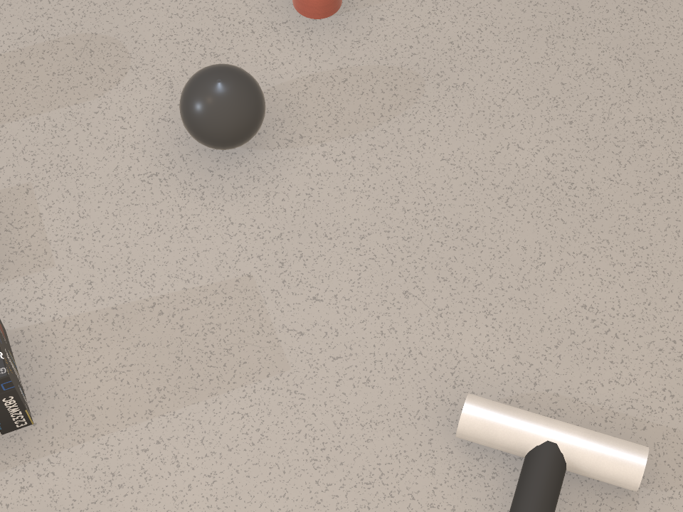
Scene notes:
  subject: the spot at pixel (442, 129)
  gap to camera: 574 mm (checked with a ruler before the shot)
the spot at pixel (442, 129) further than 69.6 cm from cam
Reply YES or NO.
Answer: NO
